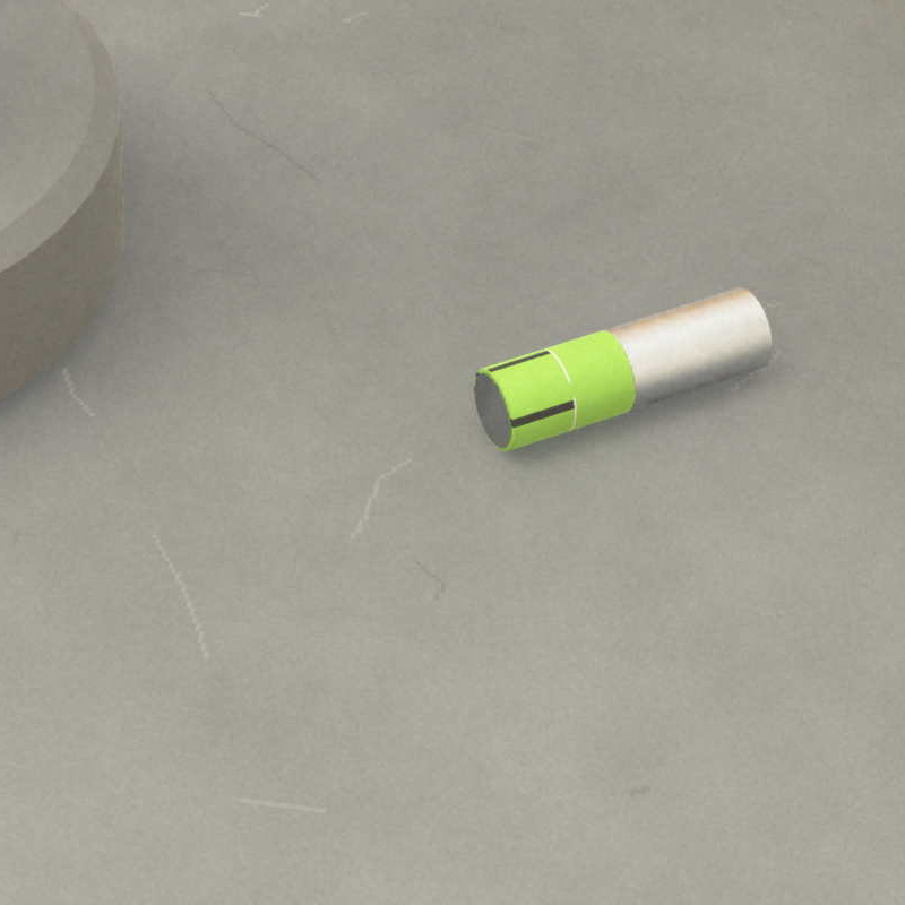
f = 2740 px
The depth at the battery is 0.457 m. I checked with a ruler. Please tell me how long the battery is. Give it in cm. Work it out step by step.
Distance ≈ 45.7 cm (as stated)
Opposite edges: (478, 414), (768, 323)
Apparent size = √((768 - 478)² + (414 - 323)²) = 304 px
True size = distance · apparent size / focal length = 45.7 · 304 / 2740 = 5.1 cm
